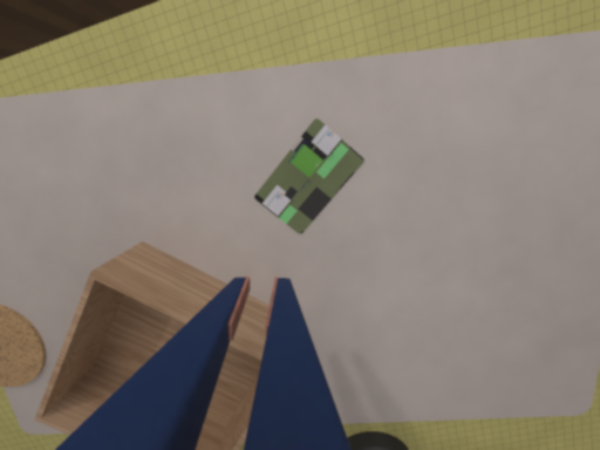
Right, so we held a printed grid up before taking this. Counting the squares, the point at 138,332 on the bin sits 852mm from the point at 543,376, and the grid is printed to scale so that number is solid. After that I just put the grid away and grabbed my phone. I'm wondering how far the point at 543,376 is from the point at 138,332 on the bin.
I get 852mm.
